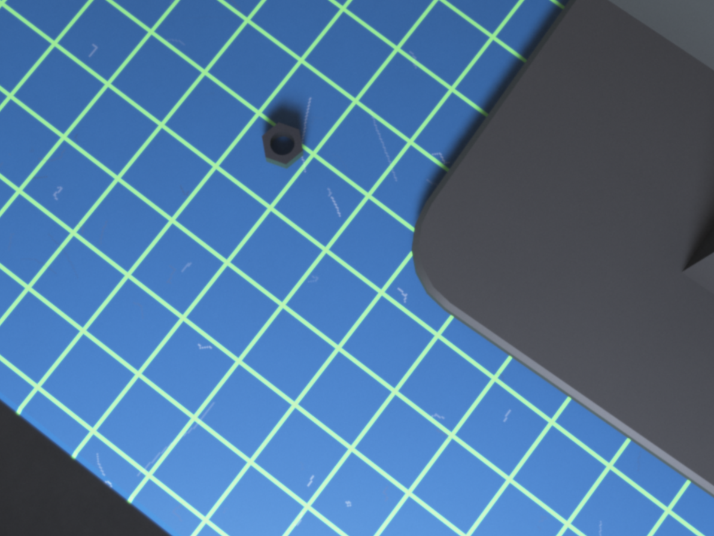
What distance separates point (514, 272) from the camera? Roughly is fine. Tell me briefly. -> The camera is 44 cm from point (514, 272).
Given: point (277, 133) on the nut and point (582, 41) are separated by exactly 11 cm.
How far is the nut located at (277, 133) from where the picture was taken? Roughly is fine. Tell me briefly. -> The camera is 46 cm from the nut located at (277, 133).
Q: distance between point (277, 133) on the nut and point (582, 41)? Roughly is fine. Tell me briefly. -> 11 cm
